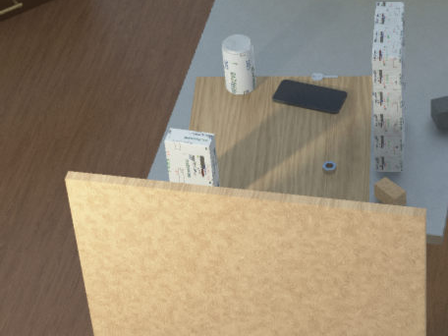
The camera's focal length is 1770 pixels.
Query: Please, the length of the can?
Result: Approximately 0.13m.
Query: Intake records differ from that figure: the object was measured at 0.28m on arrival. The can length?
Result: Using the given value, 0.28m.
